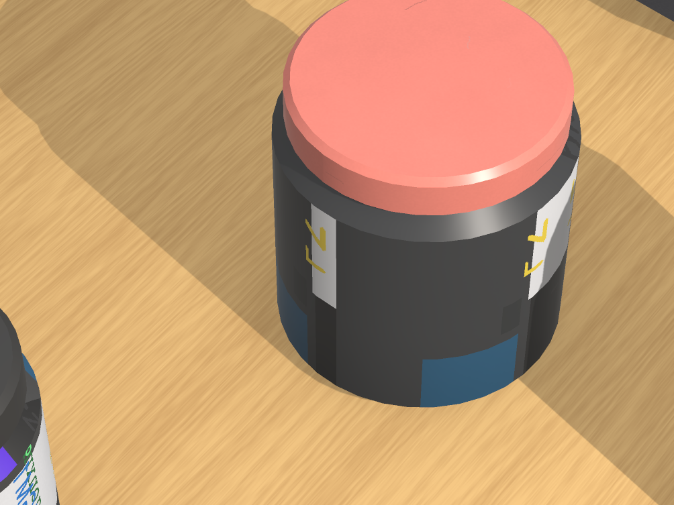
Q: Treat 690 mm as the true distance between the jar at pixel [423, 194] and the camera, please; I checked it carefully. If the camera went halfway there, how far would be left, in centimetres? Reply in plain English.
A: That comes to 34.5 cm.
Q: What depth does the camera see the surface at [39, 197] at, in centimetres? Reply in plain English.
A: It's 85.2 cm away.
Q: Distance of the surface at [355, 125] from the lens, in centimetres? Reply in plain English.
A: It's 70.3 cm away.
